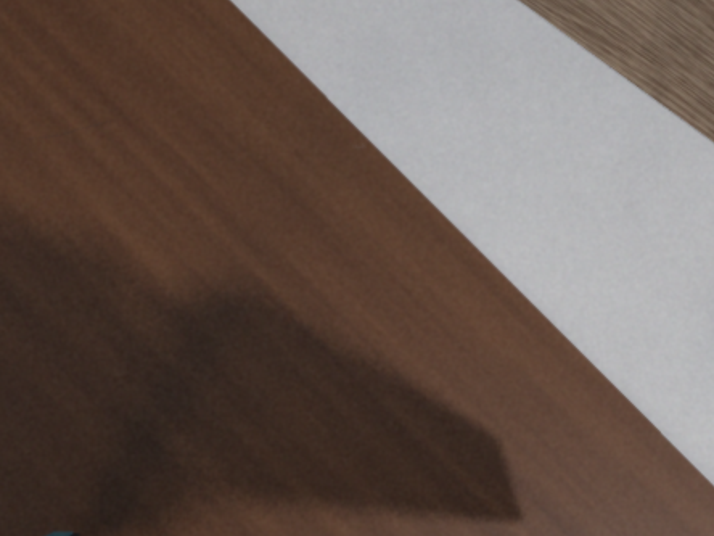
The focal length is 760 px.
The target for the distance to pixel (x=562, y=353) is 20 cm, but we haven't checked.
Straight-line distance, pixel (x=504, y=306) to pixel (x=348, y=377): 4 cm.
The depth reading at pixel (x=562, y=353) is 16 cm.
